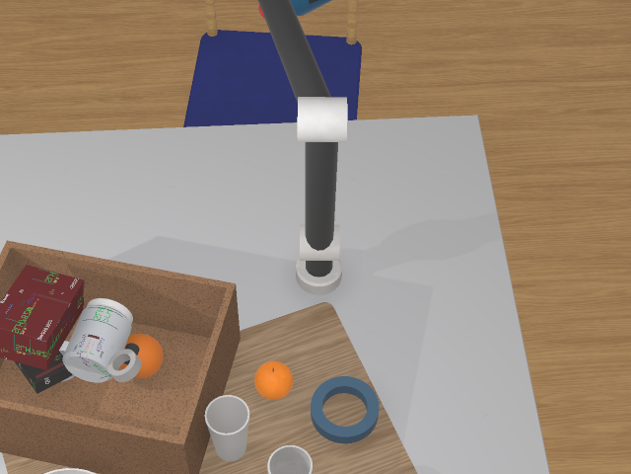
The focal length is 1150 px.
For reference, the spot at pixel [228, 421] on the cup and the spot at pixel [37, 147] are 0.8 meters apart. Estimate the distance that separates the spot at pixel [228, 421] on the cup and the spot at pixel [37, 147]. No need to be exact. 0.8 meters
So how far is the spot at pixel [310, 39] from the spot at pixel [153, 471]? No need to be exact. 1.7 meters
